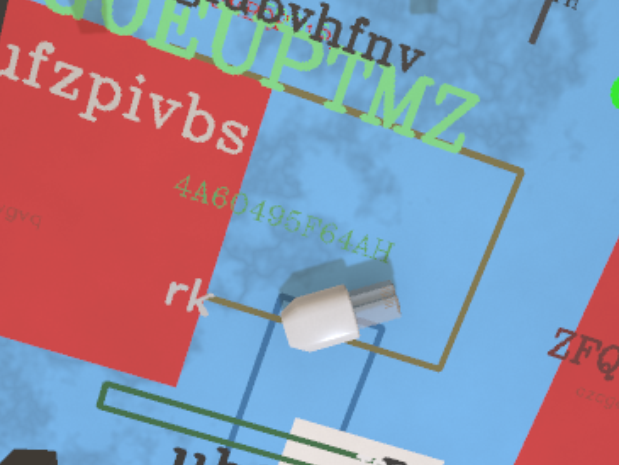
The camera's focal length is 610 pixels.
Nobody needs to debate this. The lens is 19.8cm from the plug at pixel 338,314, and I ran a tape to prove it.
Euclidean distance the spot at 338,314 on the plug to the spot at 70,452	10.9cm
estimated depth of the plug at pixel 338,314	19.8cm
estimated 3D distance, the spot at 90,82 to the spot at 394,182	10.2cm
